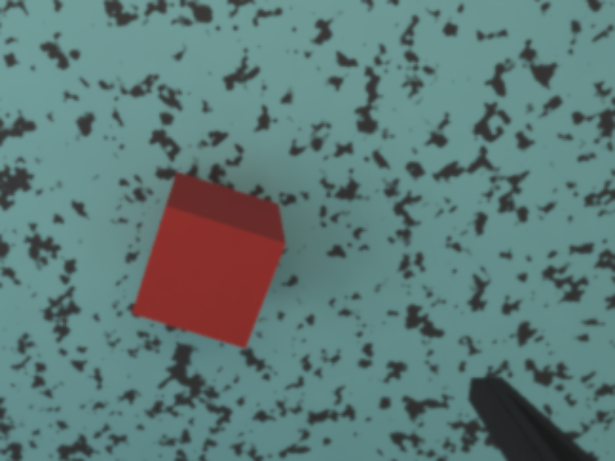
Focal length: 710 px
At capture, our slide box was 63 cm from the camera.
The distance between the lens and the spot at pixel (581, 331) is 23 cm.
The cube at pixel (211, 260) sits 18 cm from the camera.
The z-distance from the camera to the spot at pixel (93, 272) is 21 cm.
